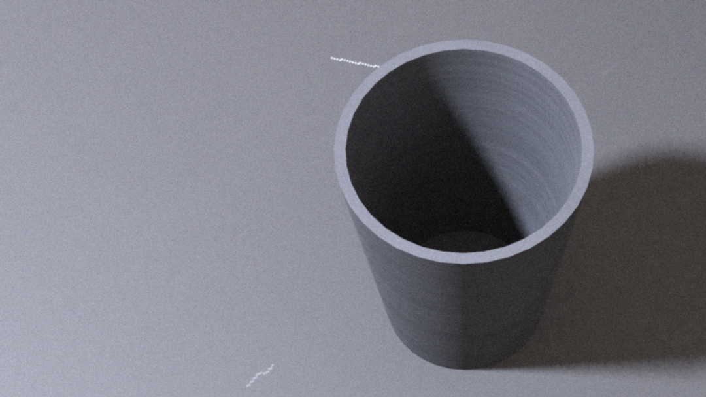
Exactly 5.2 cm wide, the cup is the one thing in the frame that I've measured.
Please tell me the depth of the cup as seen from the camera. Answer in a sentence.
The camera is 46.1 cm from the cup.
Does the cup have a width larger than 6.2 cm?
no
